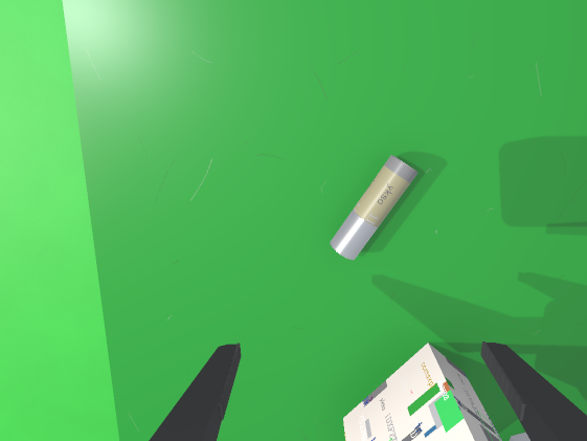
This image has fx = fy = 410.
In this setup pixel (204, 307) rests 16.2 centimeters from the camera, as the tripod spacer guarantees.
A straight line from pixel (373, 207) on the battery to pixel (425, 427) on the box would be 7.5 centimeters long.
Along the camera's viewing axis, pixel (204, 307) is 16.2 centimeters out.
